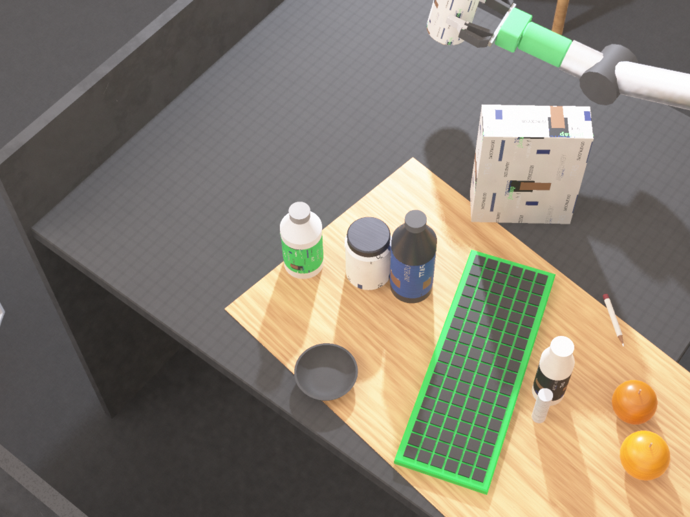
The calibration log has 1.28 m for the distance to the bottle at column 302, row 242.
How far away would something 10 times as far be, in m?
12.8 m
